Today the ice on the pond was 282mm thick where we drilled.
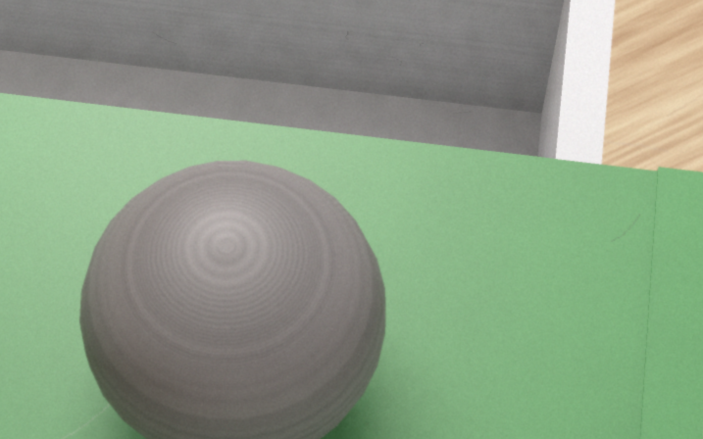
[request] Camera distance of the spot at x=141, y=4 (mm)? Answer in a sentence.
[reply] The camera sees the spot at x=141, y=4 at a depth of 397 mm.
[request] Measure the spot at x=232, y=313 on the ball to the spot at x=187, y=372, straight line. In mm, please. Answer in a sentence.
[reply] The spot at x=232, y=313 on the ball and the spot at x=187, y=372 are 10 mm apart.
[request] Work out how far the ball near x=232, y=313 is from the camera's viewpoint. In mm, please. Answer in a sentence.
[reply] Seen from the camera, the ball near x=232, y=313 lies at a depth of 247 mm.
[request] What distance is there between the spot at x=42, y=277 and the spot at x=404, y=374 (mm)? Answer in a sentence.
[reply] The vector from the spot at x=42, y=277 to the spot at x=404, y=374 has a length of 58 mm.
